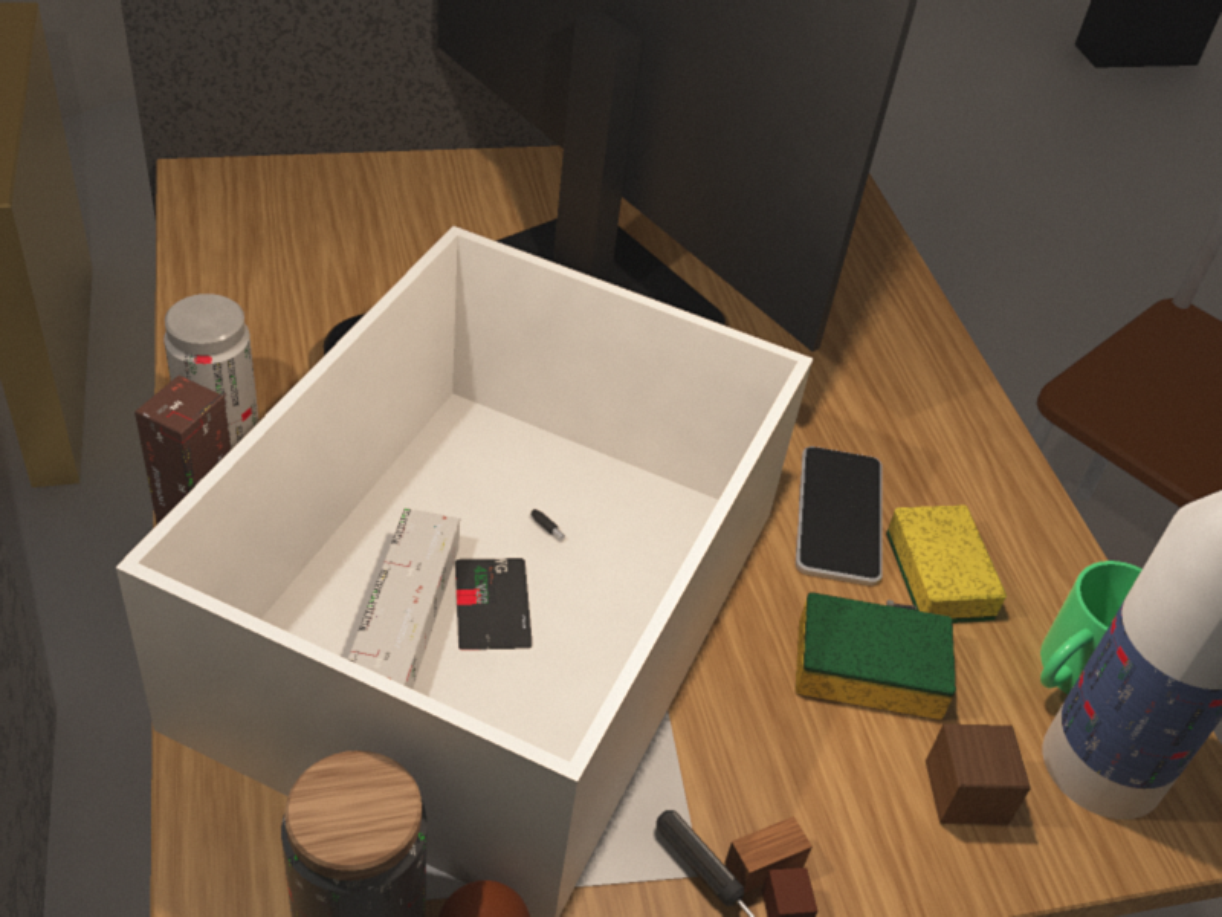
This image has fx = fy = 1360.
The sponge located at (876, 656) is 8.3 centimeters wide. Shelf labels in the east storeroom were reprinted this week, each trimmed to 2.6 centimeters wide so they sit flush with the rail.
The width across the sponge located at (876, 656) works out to 8.3 centimeters.
